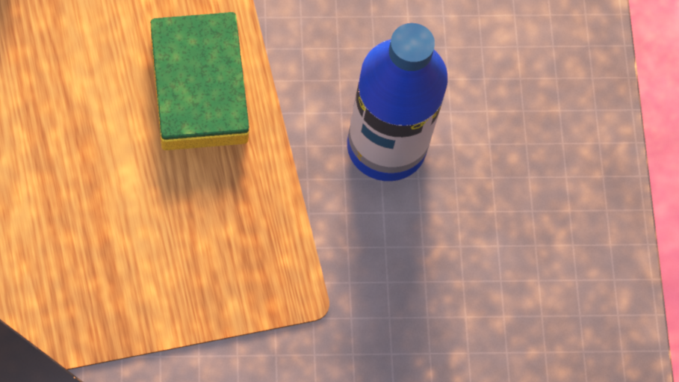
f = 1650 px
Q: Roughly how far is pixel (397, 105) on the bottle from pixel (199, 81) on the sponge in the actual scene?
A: About 17.5 centimeters
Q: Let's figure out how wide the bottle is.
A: About 5.9 centimeters
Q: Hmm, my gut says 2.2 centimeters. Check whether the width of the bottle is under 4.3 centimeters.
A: No
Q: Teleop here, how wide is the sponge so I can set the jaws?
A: About 6.7 centimeters
